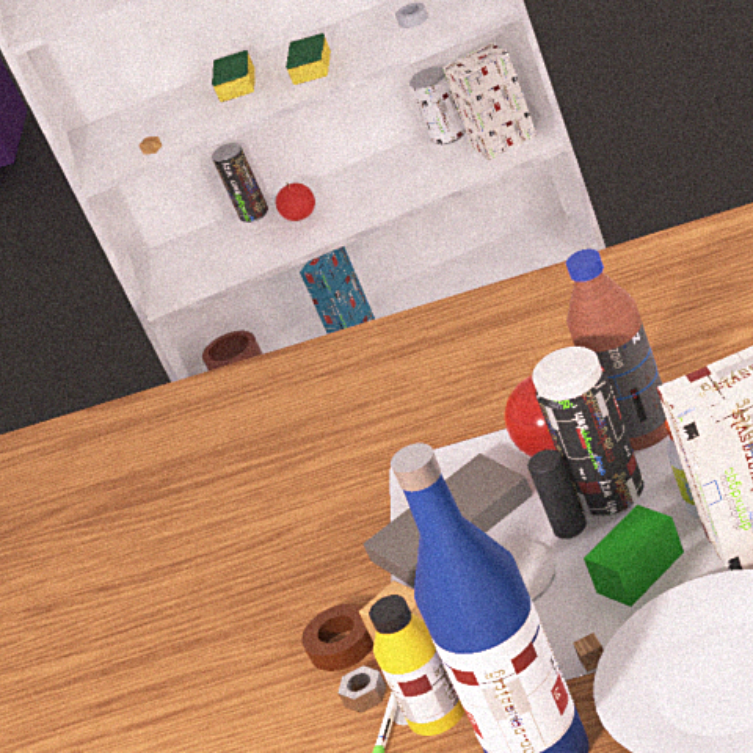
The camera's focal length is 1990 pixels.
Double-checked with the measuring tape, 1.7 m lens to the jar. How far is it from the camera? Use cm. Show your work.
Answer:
Distance ≈ 170.0 cm, as given
No estimate is needed, so the answer is 170.0 cm.
